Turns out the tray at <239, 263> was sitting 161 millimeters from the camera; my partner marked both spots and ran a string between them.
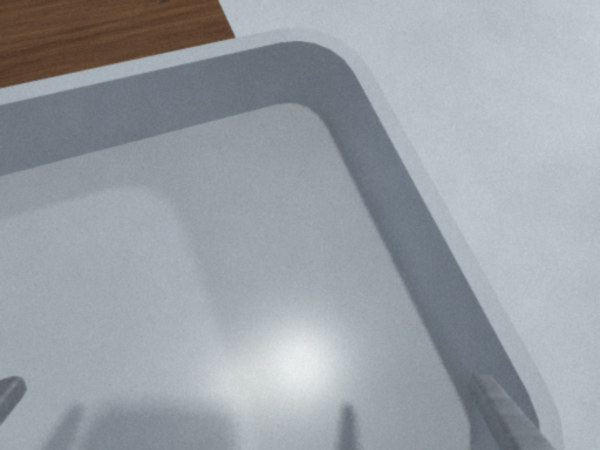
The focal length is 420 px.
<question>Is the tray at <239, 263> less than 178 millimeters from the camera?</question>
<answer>yes</answer>
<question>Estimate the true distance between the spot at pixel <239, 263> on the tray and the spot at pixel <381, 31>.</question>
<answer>143 millimeters</answer>
